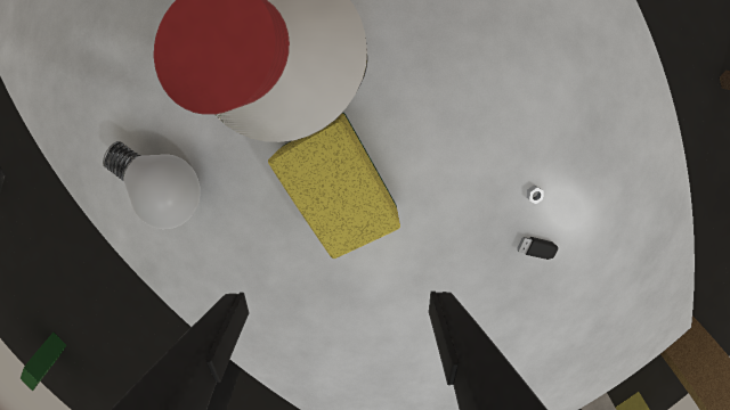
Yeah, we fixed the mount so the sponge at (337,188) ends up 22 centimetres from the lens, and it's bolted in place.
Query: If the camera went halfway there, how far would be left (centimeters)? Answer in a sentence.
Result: Going by the figure you gave, it's 11 cm.
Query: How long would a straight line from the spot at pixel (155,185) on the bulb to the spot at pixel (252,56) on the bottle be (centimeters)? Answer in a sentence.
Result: The Euclidean distance from the spot at pixel (155,185) on the bulb to the spot at pixel (252,56) on the bottle measures 18.9 cm.
